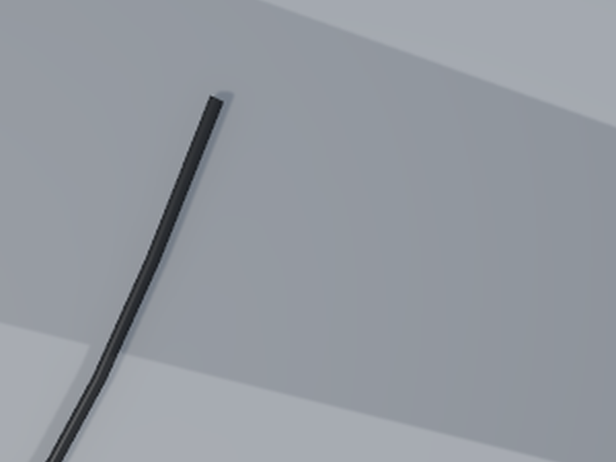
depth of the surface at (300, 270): 240 millimetres
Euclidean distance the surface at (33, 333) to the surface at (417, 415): 112 millimetres
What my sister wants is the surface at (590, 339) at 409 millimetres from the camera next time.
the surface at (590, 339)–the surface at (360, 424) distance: 69 millimetres
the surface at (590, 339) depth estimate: 238 millimetres
